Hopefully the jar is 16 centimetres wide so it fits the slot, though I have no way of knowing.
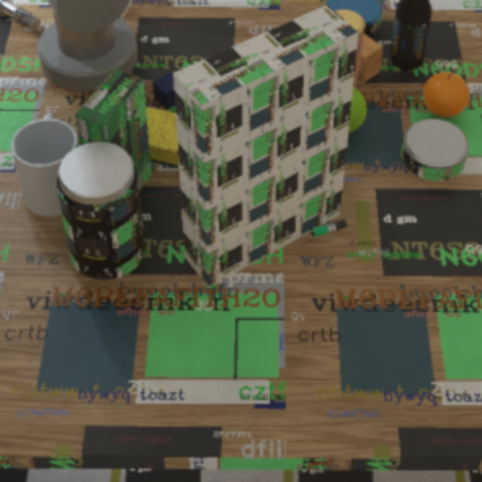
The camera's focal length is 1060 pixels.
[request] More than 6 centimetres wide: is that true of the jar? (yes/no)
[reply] Yes.
